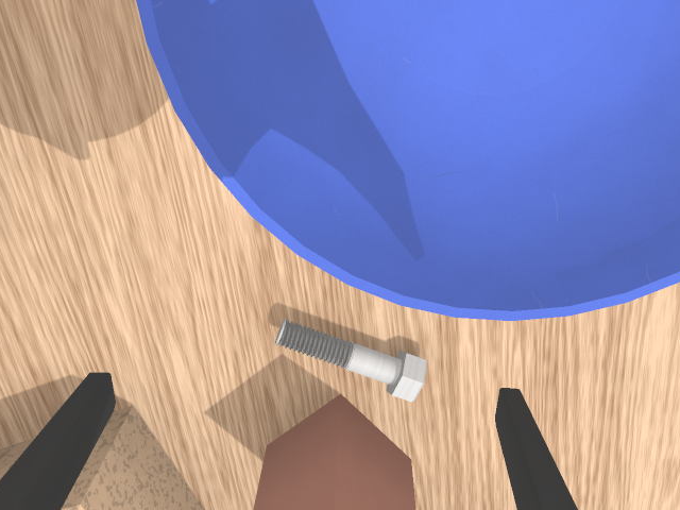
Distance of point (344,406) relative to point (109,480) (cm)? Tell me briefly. Somewhere around 8.5cm.
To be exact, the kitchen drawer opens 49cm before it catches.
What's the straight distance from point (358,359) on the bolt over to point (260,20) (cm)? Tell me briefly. Around 11.4cm.
